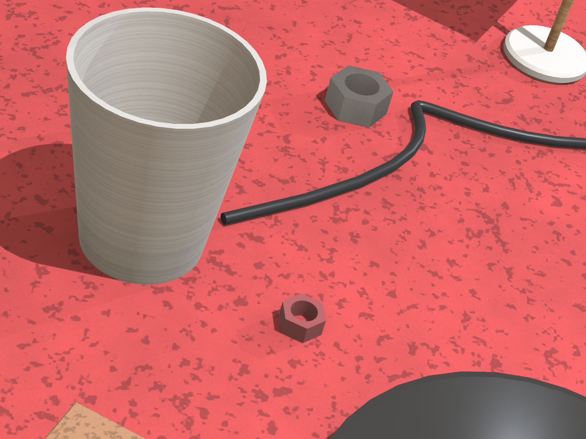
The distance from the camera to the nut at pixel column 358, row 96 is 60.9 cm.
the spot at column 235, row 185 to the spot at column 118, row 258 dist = 8.8 cm.
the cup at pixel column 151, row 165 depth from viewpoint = 45 cm.
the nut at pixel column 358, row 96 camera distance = 60.9 cm.
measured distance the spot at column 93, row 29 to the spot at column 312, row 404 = 17.2 cm.
